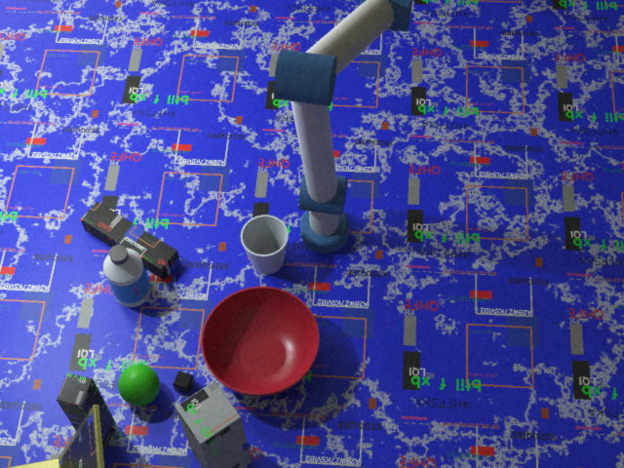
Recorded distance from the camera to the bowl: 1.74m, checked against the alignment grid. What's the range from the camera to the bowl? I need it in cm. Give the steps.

Distance: about 174.0 cm (as stated)
No estimate is needed, so the answer is 174.0 cm.
